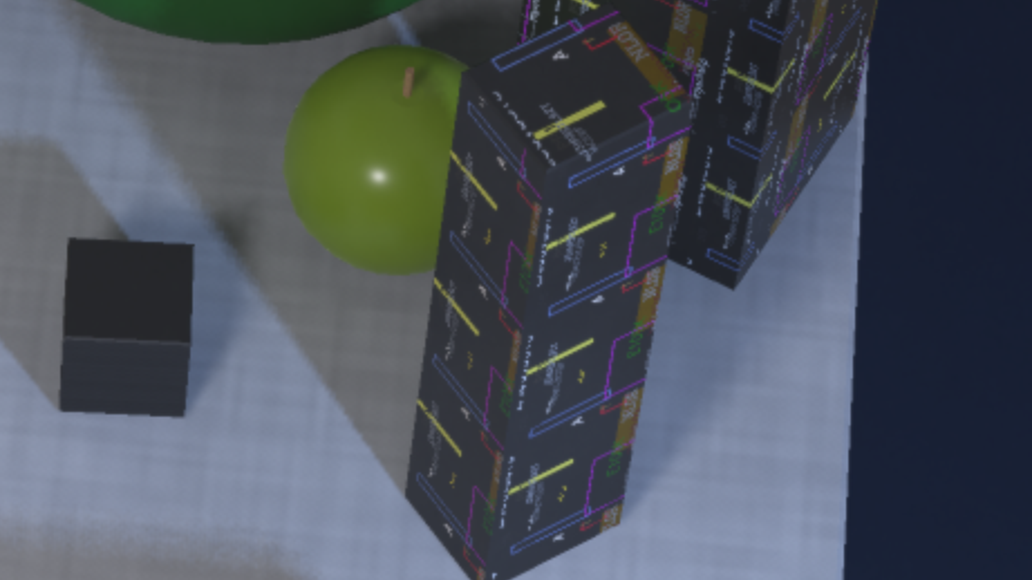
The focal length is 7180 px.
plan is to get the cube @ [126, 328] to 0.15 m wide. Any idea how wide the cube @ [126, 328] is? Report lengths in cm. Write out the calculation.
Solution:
Distance ≈ 195.4 cm
Edges: (62, 324), (190, 330)
Apparent size = √((190 − 62)² + (330 − 324)²) = 128 px
Physical size = distance × apparent size / focal length = 195.4 × 128 / 7180 = 3.5 cm
